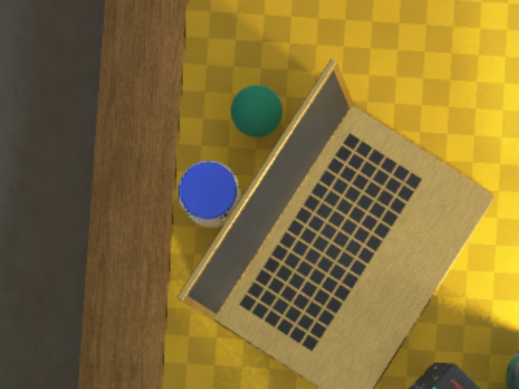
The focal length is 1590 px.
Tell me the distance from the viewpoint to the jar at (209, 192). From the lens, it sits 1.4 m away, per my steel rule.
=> 1.4 m
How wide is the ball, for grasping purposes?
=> 0.04 m
